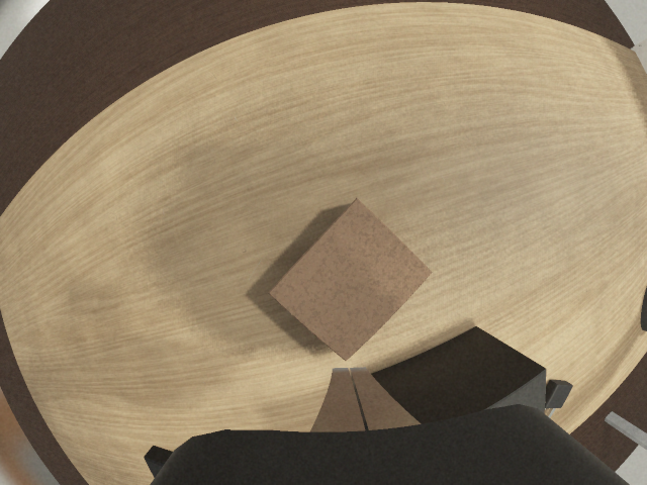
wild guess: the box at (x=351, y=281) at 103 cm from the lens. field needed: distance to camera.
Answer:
15 cm
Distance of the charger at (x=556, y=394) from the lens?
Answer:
15.5 cm
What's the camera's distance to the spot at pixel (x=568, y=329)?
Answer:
16.9 cm
